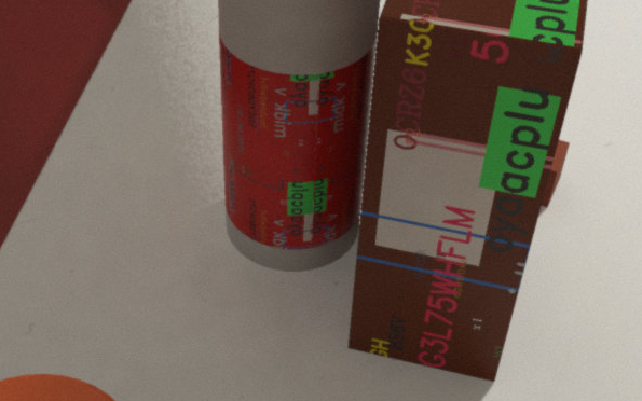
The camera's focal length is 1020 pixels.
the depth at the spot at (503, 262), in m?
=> 0.384 meters
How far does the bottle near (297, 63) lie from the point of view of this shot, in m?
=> 0.39 meters
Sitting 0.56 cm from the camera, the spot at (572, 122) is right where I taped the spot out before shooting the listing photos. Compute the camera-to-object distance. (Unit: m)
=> That 0.56 cm doesn't fit this picture. I'd estimate 0.561 meters.
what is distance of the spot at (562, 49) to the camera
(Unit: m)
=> 0.316 meters
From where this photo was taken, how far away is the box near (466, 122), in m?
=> 0.344 meters
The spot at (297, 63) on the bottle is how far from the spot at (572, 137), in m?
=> 0.216 meters
